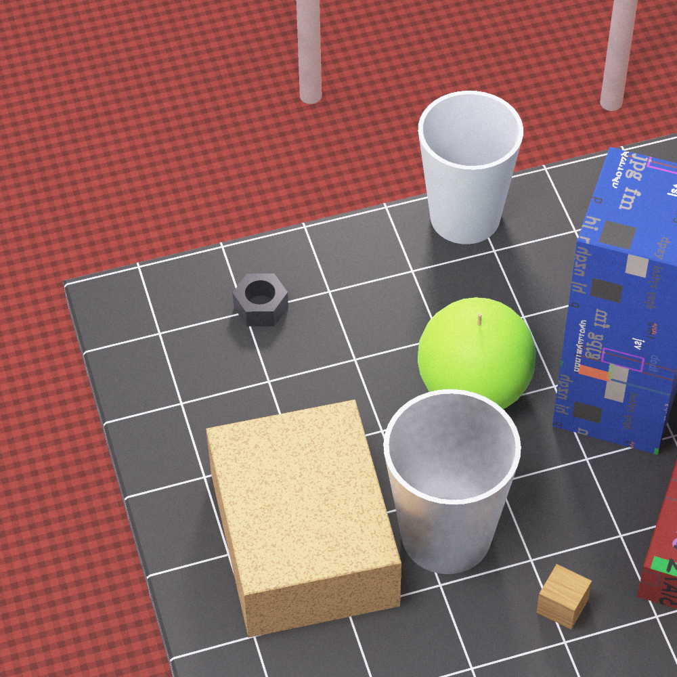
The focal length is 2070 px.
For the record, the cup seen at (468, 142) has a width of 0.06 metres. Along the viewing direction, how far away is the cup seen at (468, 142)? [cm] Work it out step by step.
Actual span ≈ 6.0 cm (given)
Endpoints: (422, 154), (511, 178)
Span in the image = √((511 - 422)² + (178 - 154)²) = 92 px
Depth = focal length · actual span / span in the image = 2070 · 6.0 / 92 = 135.0 cm
